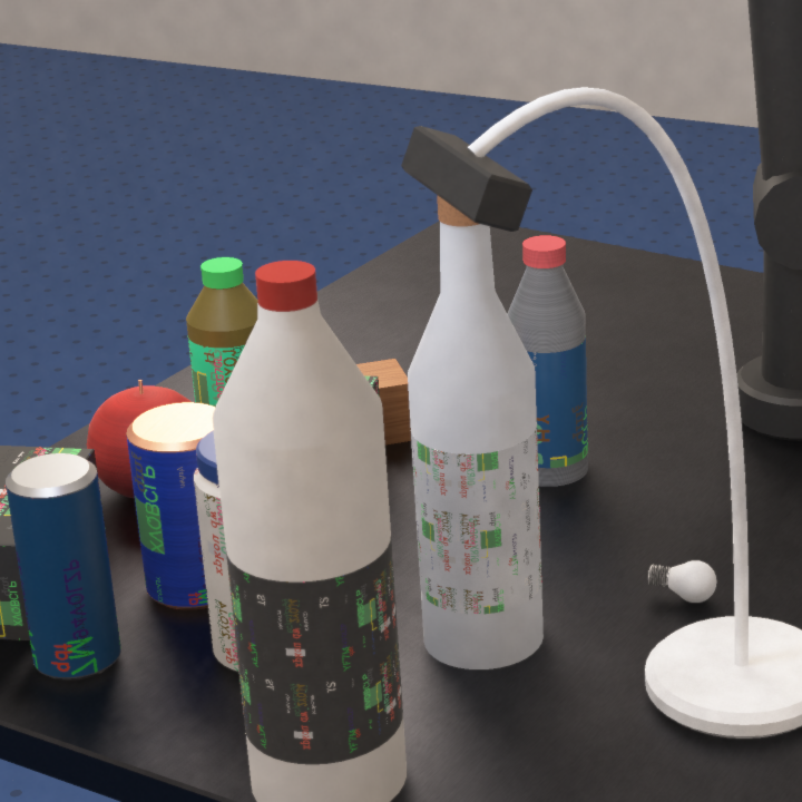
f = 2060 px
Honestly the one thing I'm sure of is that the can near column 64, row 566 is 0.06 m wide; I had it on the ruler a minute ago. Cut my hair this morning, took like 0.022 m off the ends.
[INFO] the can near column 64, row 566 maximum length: 0.16 m.
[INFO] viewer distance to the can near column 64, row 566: 1.43 m.
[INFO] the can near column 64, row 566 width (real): 0.06 m.
